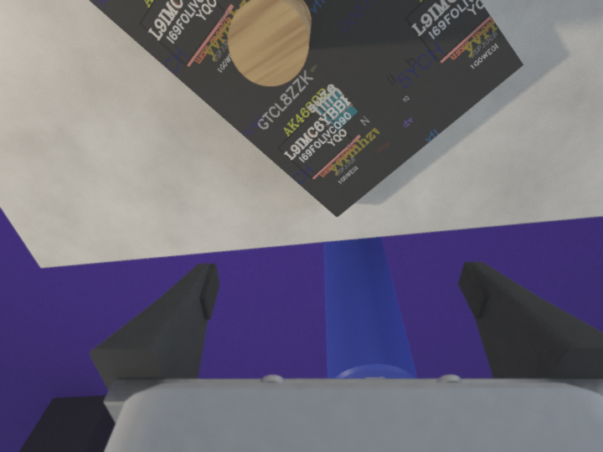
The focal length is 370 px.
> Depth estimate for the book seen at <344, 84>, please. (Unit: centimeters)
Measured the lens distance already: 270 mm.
27 cm
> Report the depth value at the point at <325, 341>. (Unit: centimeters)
226.4 cm
